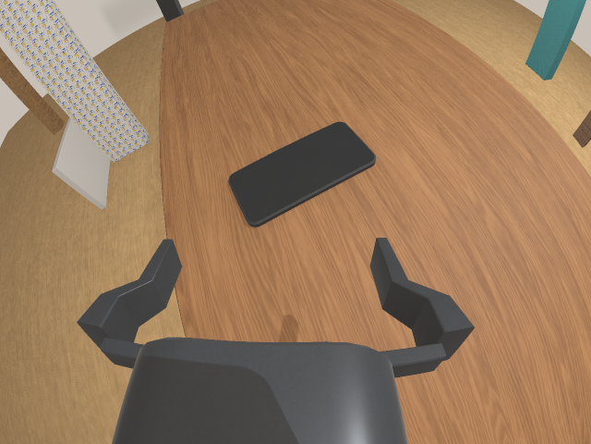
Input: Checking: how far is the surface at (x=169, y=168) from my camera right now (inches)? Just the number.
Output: 12.7
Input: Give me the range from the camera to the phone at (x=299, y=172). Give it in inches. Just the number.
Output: 10.9
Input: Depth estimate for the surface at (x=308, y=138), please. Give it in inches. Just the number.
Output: 11.6
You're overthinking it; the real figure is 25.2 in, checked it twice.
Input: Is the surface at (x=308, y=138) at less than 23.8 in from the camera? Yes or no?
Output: no
